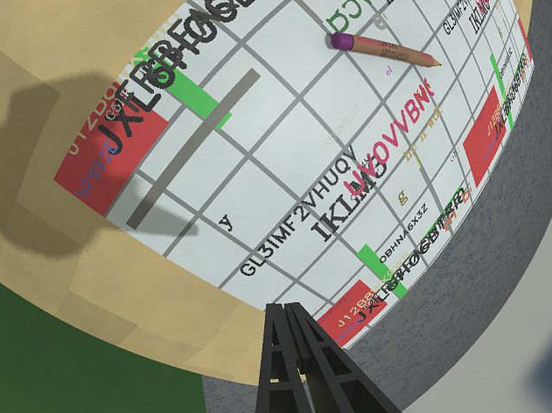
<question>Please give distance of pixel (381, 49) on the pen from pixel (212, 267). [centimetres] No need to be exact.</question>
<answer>18 centimetres</answer>
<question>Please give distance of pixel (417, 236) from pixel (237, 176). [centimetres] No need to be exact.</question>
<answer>18 centimetres</answer>
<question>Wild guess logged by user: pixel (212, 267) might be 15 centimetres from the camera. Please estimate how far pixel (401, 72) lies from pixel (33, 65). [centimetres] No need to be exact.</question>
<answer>24 centimetres</answer>
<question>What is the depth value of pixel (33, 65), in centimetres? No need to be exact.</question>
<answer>8 centimetres</answer>
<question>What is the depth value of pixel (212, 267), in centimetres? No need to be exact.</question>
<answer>16 centimetres</answer>
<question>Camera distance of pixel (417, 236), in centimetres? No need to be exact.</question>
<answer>22 centimetres</answer>
